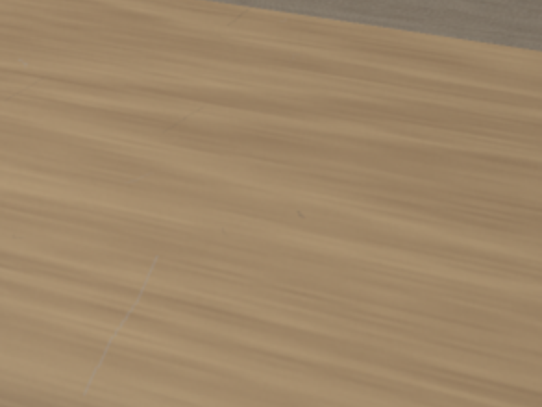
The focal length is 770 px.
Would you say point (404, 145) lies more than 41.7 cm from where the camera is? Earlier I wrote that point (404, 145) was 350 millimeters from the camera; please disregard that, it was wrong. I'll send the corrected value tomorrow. No.
